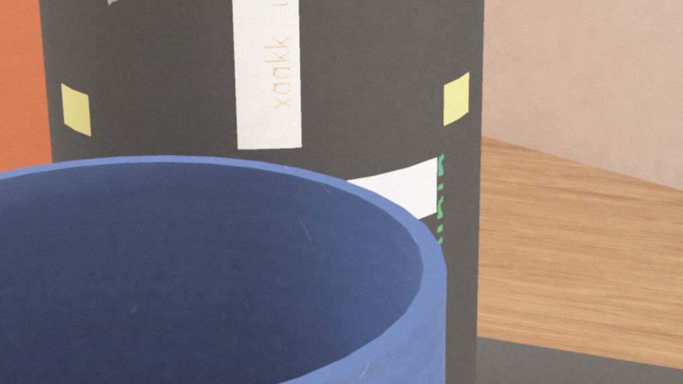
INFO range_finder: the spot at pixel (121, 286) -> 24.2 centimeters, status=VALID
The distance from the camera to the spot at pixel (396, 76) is 27 centimeters.
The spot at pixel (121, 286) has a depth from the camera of 24.2 centimeters.
